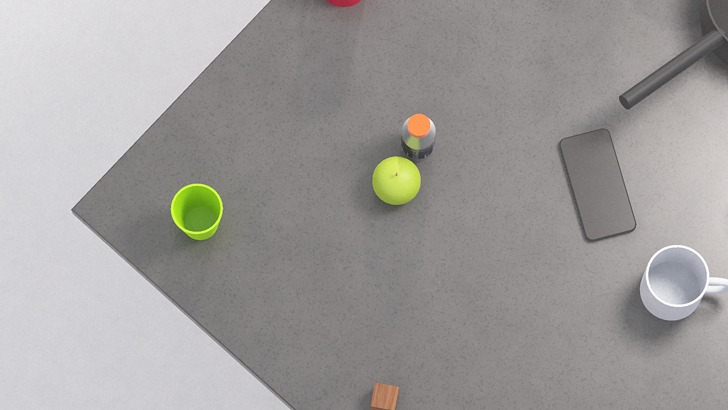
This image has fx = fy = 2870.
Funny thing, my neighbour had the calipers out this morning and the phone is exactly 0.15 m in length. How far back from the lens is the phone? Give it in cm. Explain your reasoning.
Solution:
Physical size = 15.0 cm, as given
Edge pixels: (582, 133), (612, 236)
Size in the image = √((612 - 582)² + (236 - 133)²) = 107 px
Depth = focal length · physical size / size in the image = 2870 · 15.0 / 107 = 402.3 cm
